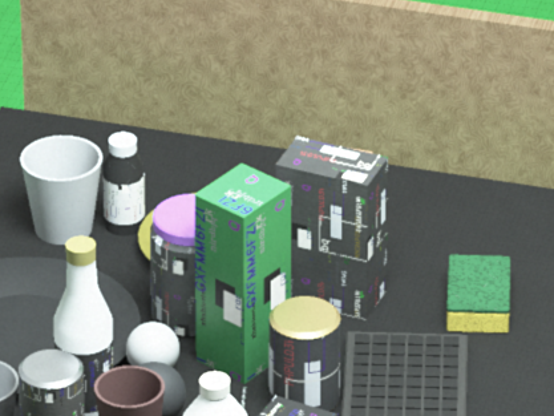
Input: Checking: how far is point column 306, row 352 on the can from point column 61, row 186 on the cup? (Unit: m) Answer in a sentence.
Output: It comes to 0.41m.
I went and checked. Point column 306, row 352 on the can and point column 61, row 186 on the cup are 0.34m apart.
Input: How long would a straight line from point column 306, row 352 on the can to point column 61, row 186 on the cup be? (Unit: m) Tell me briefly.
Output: 0.34m, as you mentioned.
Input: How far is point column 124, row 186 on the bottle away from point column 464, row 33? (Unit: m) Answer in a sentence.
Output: It comes to 0.37m.
